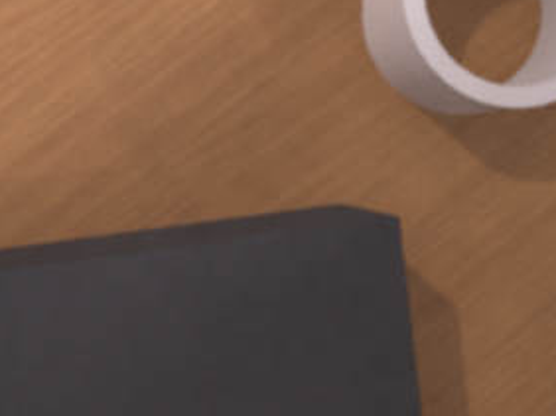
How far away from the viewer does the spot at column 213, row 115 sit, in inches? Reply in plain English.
About 12.6 in from the camera.
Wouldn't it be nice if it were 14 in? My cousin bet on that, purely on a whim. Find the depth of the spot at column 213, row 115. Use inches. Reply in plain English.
Its depth is about 12.6 in.
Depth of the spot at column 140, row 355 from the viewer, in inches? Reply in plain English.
Maybe 9.8 in.
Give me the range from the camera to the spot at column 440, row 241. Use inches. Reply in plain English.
13.6 in, roughly.
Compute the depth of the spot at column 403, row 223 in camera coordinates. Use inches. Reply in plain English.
The depth is 13.4 in.
